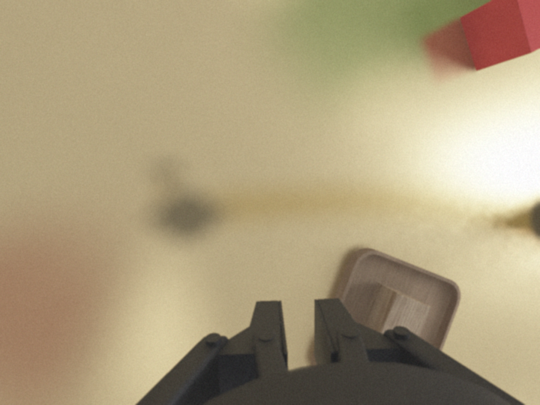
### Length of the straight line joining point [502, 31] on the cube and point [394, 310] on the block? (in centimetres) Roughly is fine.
Roughly 27 cm in a straight line.

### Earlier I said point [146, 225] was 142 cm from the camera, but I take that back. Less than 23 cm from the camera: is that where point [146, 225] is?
no

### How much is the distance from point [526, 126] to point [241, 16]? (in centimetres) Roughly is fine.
roughly 33 cm

